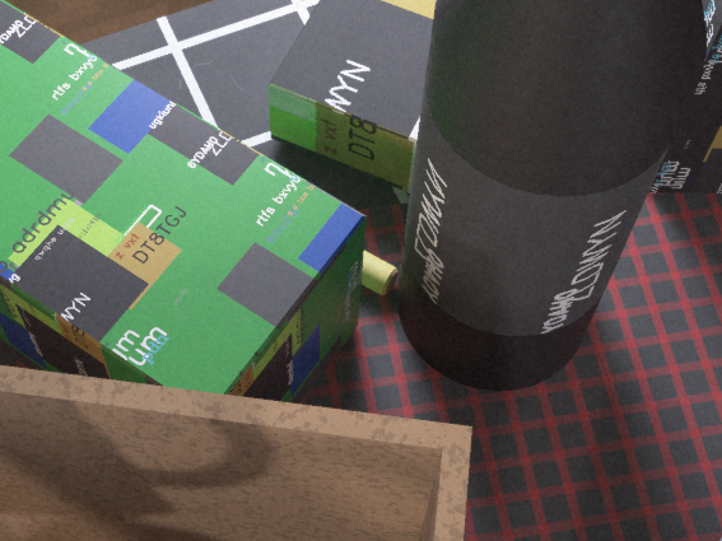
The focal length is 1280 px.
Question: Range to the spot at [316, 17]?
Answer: I'd say 415 millimetres.

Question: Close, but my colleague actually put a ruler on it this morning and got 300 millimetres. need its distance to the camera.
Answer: From what you told me, 300 millimetres.

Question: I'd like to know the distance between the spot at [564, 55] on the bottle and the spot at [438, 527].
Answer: I get 69 millimetres.

